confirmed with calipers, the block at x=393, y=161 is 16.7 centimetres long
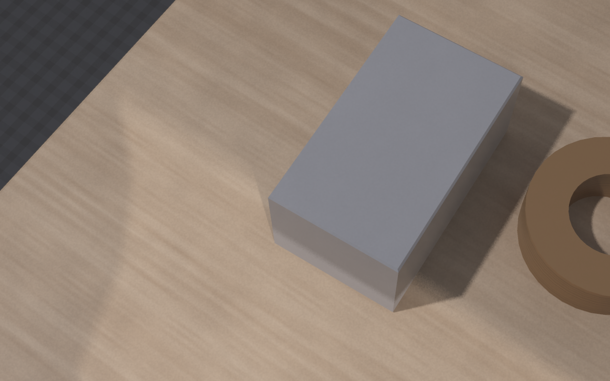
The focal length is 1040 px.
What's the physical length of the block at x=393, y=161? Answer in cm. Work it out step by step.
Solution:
Physical span = 16.7 cm (as stated)
So the length is 16.7 cm.
